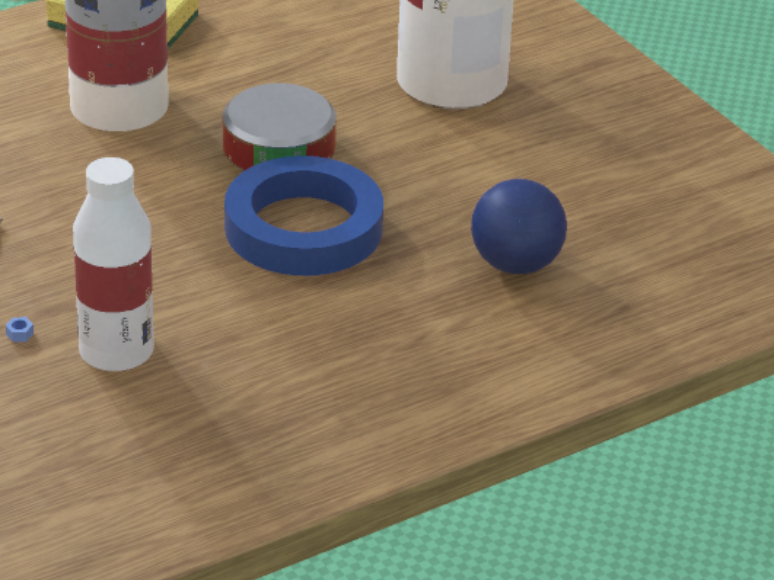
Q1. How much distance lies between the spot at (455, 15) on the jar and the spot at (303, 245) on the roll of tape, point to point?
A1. 0.24 m.

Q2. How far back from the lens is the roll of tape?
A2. 1.64 m.

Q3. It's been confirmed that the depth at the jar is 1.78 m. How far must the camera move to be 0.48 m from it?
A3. 1.3 m.

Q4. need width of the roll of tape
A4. 0.11 m.

